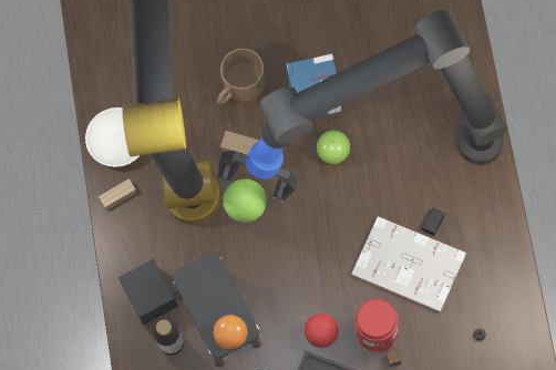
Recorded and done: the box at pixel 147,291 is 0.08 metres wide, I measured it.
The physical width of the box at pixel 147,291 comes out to 0.08 metres.
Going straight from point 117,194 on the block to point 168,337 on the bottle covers 0.37 metres.
